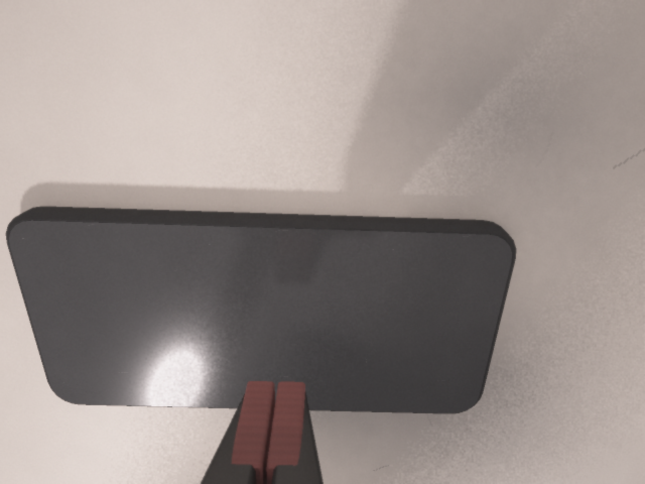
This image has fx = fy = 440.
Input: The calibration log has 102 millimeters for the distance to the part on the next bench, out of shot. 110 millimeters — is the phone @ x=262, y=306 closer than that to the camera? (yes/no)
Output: No
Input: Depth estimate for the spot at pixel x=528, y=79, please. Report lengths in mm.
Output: 117 millimeters
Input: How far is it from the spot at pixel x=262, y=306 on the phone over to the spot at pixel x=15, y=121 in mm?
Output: 87 millimeters
